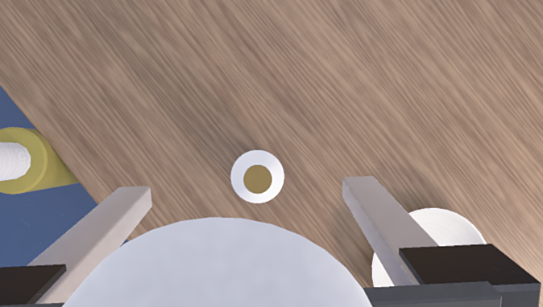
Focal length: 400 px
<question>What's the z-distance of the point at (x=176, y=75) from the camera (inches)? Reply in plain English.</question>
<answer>Depth: 22.1in.</answer>
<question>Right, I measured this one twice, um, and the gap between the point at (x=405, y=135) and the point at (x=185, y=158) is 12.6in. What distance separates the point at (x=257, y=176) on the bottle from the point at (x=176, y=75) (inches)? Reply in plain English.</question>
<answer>I get 9.3in.</answer>
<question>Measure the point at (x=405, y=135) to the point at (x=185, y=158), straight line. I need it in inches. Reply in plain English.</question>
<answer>It comes to 12.6in.</answer>
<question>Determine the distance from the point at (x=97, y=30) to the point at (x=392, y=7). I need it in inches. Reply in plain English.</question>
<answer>It comes to 16.8in.</answer>
